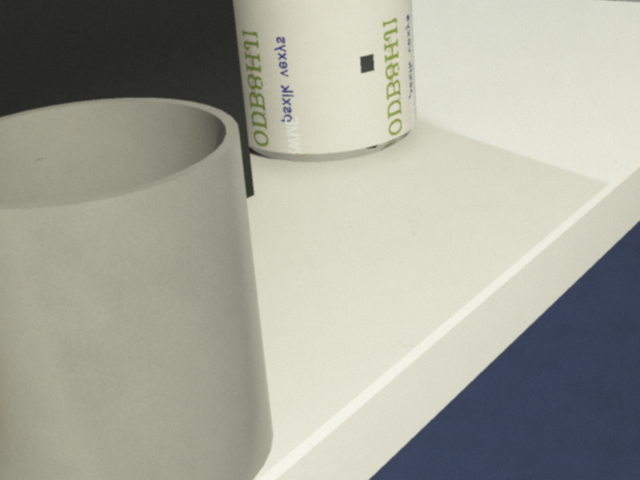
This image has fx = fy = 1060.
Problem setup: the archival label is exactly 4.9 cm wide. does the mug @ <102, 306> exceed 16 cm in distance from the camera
Yes.
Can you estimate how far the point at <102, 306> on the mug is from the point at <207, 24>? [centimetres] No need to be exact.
20
